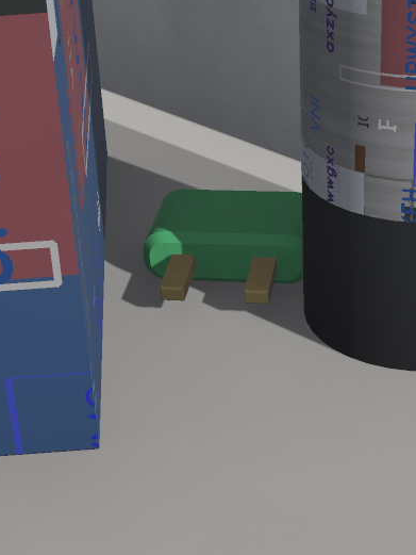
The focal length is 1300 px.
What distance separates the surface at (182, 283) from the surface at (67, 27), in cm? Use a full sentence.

Going straight from the surface at (182, 283) to the surface at (67, 27) covers 7.7 cm.

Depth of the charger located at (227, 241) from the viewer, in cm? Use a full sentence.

The depth at the charger located at (227, 241) is 34.8 cm.

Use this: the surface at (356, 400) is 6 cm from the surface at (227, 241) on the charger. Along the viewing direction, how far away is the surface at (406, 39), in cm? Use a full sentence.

The surface at (406, 39) has a depth from the camera of 25.2 cm.

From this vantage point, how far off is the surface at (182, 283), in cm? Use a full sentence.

The surface at (182, 283) has a depth from the camera of 30.9 cm.

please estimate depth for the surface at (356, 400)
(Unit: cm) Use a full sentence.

The distance between the lens and the surface at (356, 400) is 27.9 cm.

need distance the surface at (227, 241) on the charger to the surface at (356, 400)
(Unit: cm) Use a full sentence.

Measured in 3D, the distance from the surface at (227, 241) on the charger to the surface at (356, 400) is 6 cm.

